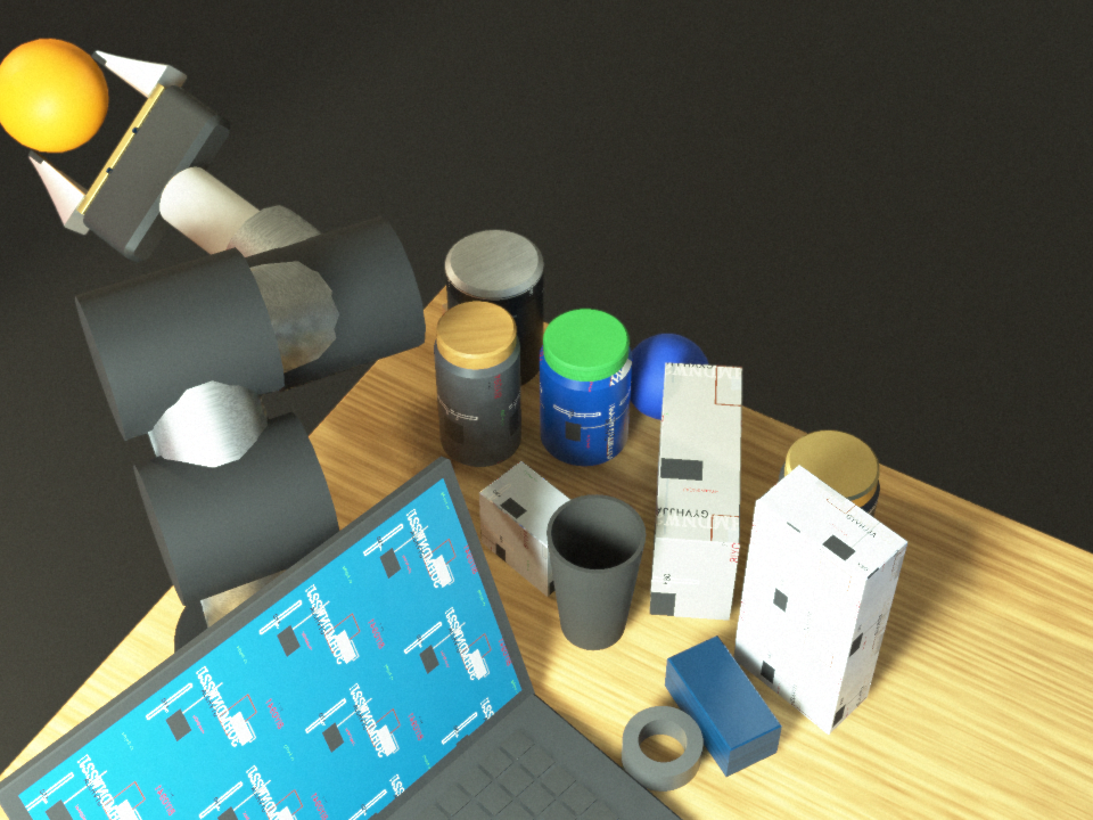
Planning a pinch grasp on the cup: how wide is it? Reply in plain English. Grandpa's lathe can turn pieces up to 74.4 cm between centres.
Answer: Just about 5.6 cm.
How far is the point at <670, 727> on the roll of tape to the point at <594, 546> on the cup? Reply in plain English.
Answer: Somewhere around 13.3 cm.
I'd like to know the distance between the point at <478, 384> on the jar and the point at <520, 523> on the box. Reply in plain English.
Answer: Around 10.7 cm.
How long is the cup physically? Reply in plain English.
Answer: It comes to about 11.1 cm.
